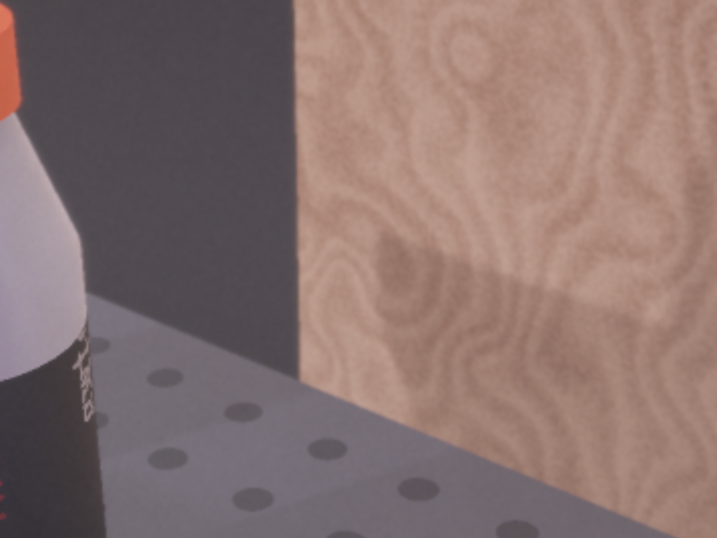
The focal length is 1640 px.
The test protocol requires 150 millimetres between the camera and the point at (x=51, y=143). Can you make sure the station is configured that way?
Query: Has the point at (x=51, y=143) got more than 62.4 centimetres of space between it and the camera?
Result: Yes.
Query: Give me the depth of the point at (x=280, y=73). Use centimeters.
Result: 135.6
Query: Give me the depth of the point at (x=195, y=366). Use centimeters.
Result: 40.8
